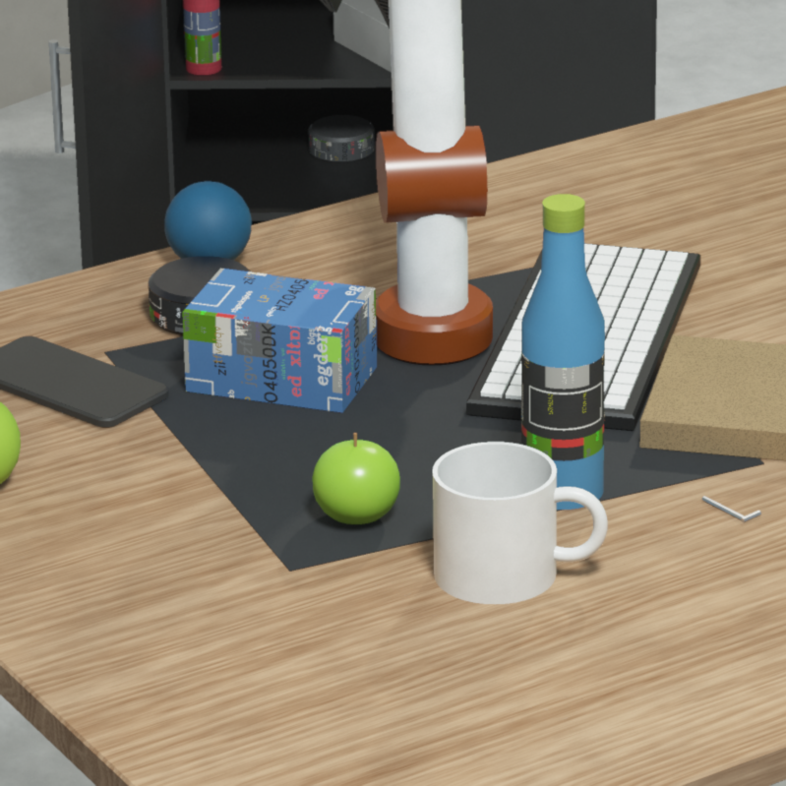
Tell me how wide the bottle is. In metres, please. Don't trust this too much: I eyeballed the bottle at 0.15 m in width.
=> Around 0.06 m.
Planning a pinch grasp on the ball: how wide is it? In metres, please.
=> Around 0.07 m.
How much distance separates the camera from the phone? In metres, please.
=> Around 3.03 m.
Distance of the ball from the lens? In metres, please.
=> Around 3.2 m.
